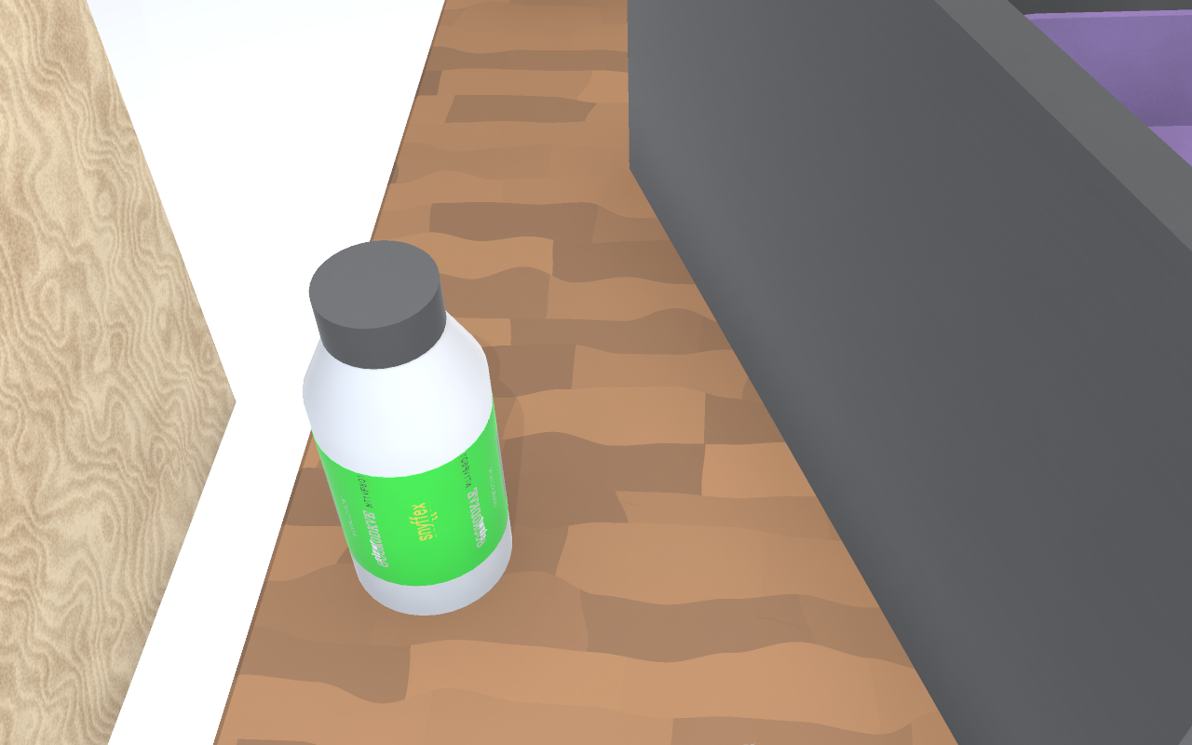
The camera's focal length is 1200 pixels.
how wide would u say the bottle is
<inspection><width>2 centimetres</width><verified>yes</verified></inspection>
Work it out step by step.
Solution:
Physical size ≈ 2.0 cm (given)
There's nothing to calculate: the width is 2.0 cm.
